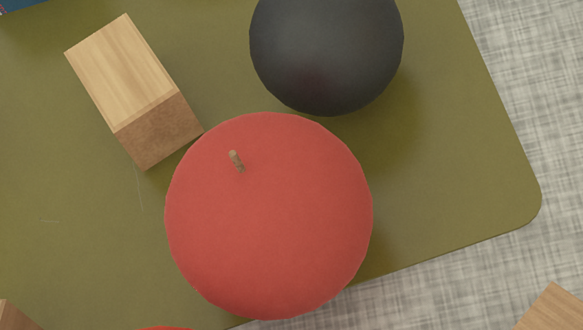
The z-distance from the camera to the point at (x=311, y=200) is 33.1 cm.
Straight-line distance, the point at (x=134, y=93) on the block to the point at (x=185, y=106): 2 cm.
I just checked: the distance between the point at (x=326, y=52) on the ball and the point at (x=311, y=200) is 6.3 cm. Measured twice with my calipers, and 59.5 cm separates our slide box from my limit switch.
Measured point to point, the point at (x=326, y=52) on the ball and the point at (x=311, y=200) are 6.3 cm apart.
